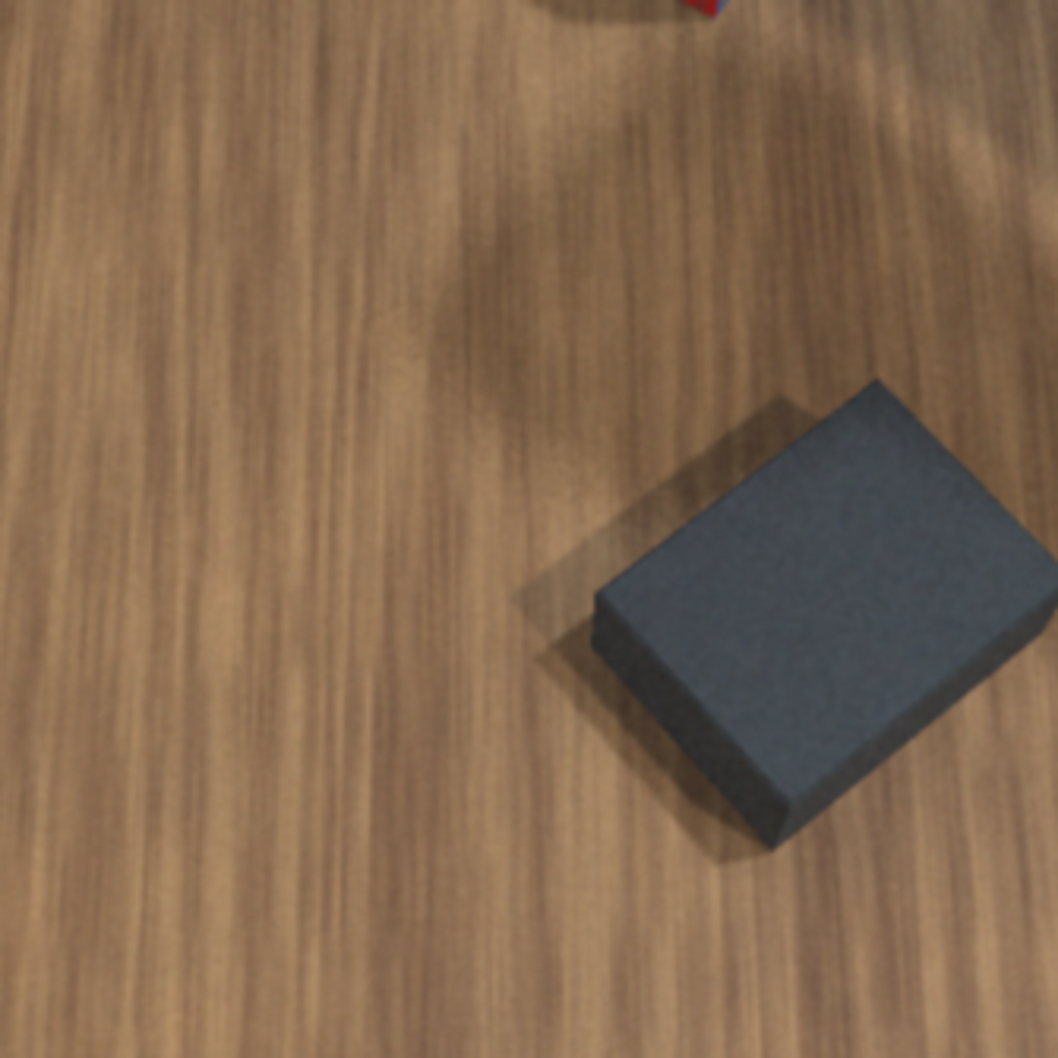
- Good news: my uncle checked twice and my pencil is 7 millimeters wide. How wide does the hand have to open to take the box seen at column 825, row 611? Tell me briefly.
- My estimate is 66 millimeters.
